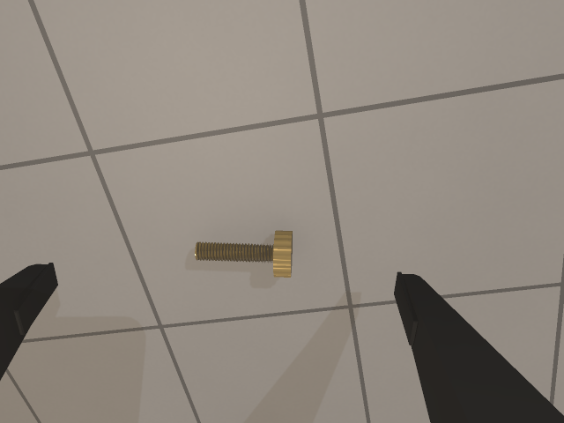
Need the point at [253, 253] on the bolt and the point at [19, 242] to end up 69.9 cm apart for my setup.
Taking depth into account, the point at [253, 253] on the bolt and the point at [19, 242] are 5.4 cm apart.
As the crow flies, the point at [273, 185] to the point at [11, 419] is 10.7 cm.
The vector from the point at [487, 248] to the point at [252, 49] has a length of 6.3 cm.
